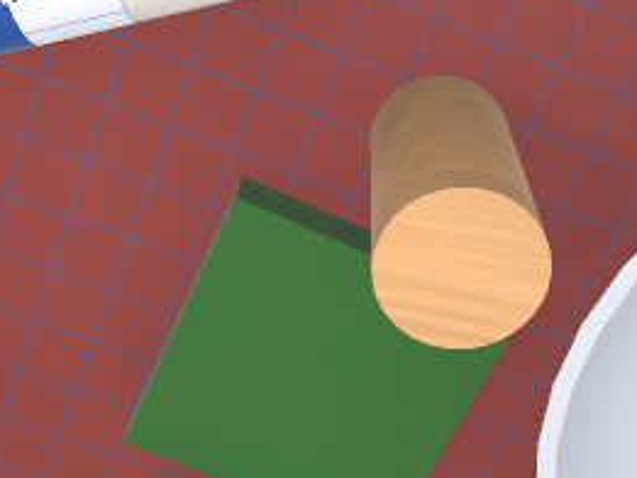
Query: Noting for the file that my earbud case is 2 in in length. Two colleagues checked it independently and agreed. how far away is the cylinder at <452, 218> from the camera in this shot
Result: approximately 5.7 in
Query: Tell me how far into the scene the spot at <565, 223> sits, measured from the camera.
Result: approximately 7.7 in
